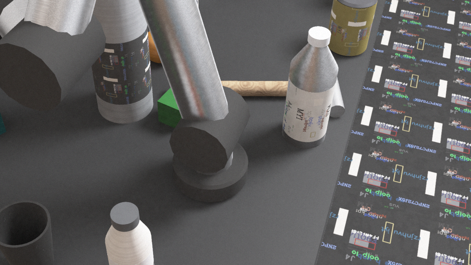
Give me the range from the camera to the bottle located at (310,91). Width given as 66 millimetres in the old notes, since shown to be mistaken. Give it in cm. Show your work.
True span ≈ 6.6 cm
Edge pixels: (288, 83), (334, 91)
Span in pixels = √((334 - 288)² + (91 - 83)²) = 47 px
Focal length ≈ 620 px
Distance = focal length × true span / span in pixels = 620 × 6.6 / 47 = 87.1 cm
